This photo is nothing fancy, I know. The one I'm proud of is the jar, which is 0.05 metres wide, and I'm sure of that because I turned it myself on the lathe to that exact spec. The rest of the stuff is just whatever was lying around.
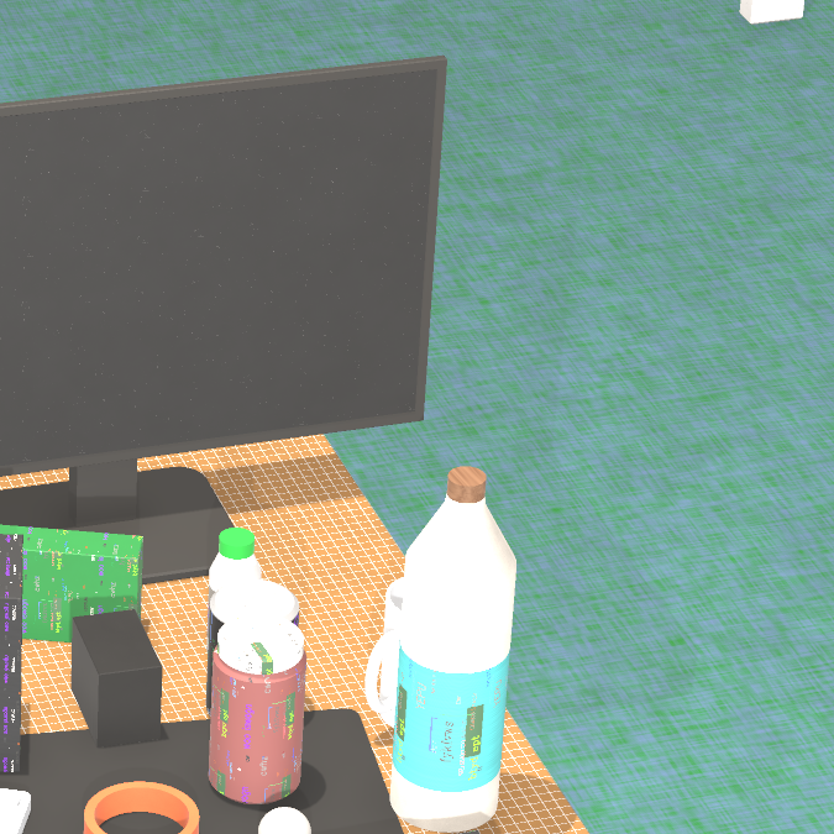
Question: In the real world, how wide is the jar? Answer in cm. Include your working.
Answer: Actual size ≈ 5.0 cm (given)
So the width is 5.0 cm.
